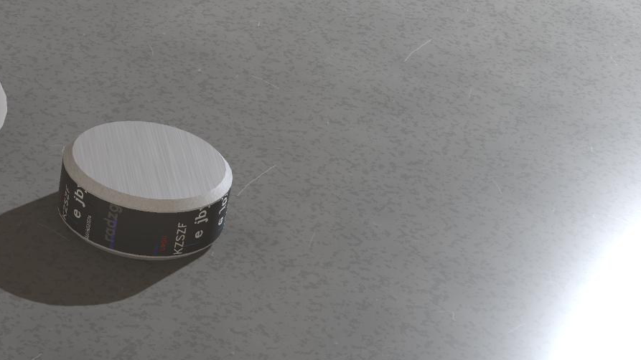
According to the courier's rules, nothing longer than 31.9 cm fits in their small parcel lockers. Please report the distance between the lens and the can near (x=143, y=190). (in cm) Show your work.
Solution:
Real size: about 8.3 cm
Edge pixels: (60, 175), (226, 205)
Size in pixels = sqrt((226 - 60)^2 + (205 - 175)^2) = 169 px
Focal length: about 1620 px
Distance from the camera = focal length * real size / size in pixels = 1620 * 8.3 / 169 = 79.6 cm
